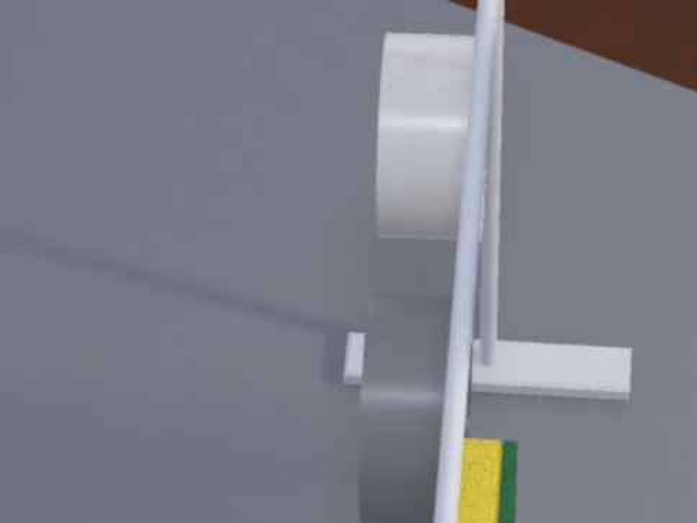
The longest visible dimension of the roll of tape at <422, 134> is 0.09 m.
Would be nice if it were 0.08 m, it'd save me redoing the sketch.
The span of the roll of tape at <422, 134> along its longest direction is 0.09 m.
